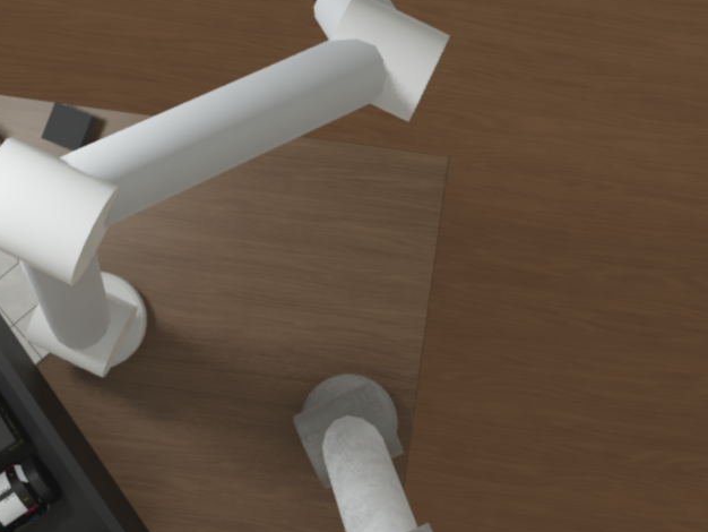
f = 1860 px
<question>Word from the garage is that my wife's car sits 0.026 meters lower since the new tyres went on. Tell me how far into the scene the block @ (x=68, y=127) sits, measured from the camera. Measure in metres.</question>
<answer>~1.96 meters</answer>
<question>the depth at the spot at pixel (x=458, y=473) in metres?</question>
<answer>~2.96 meters</answer>
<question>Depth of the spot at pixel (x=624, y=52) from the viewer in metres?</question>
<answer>~2.95 meters</answer>
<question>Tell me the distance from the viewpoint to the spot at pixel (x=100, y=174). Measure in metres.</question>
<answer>~1.36 meters</answer>
